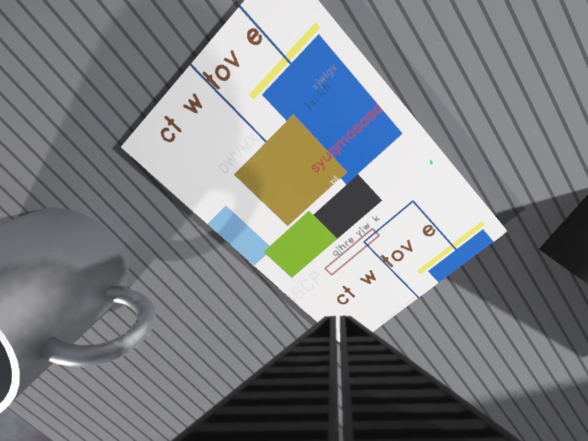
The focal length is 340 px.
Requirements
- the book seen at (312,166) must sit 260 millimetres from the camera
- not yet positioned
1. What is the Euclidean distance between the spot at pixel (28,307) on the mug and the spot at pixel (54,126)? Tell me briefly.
About 106 millimetres apart.
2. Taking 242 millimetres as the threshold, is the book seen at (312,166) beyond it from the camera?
No
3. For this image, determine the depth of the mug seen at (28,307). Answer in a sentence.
That's 168 millimetres.
